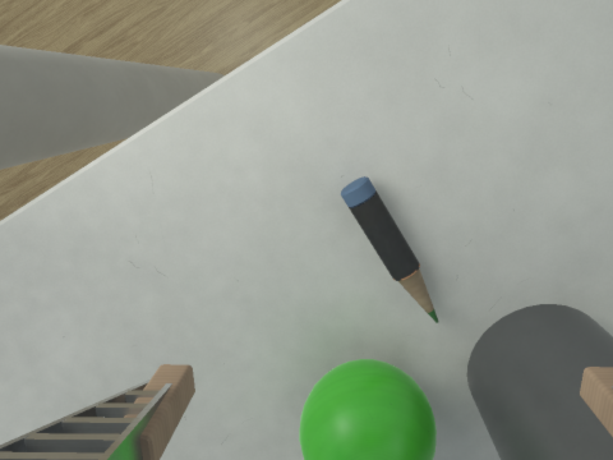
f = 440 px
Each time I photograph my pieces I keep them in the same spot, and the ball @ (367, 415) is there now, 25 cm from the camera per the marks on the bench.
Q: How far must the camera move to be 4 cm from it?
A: 21 cm.
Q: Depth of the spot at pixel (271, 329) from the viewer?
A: 32 cm.
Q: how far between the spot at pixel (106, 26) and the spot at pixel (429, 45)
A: 127 cm.
